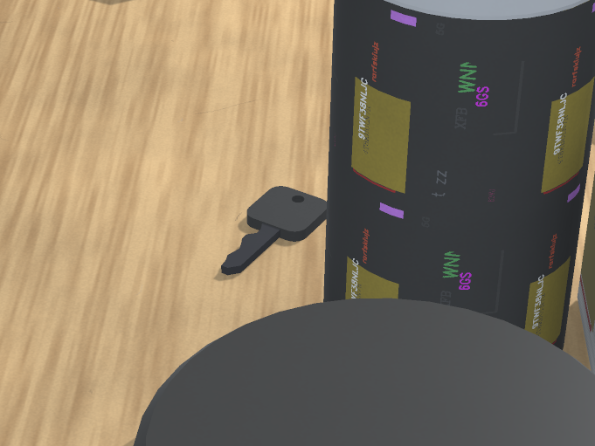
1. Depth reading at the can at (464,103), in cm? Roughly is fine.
40
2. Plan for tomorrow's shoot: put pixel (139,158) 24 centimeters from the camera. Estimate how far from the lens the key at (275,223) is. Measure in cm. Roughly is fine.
52
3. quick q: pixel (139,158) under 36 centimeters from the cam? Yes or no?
No.
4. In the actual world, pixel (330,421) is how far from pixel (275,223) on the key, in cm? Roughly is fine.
26
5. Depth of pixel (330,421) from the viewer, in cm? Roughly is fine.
27
